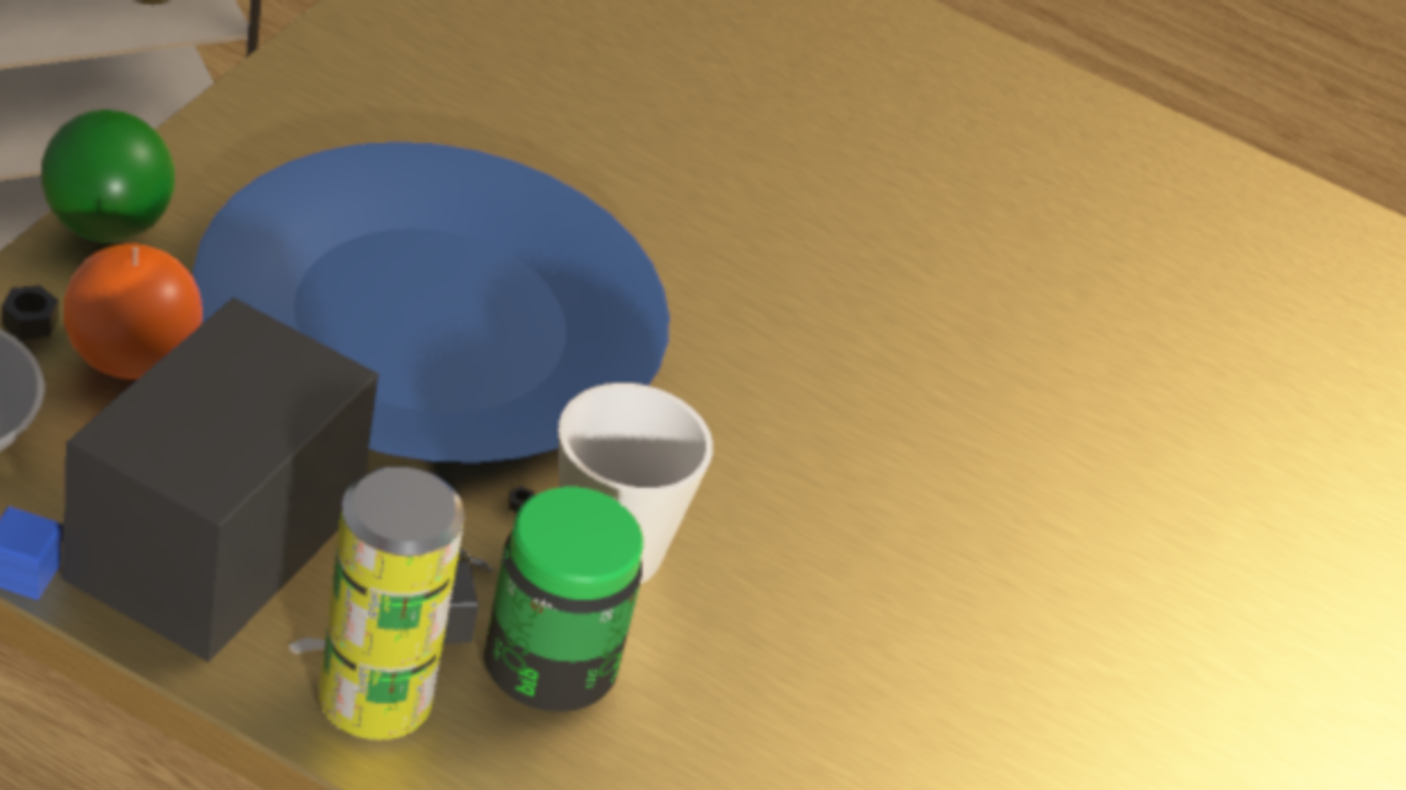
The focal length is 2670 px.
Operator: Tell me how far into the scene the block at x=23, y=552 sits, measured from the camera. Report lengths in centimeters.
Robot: Approximately 124.3 cm
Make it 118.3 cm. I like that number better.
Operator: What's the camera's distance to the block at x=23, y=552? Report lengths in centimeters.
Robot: Approximately 124.3 cm
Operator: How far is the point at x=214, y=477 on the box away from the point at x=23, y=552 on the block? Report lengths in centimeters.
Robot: Approximately 10.7 cm
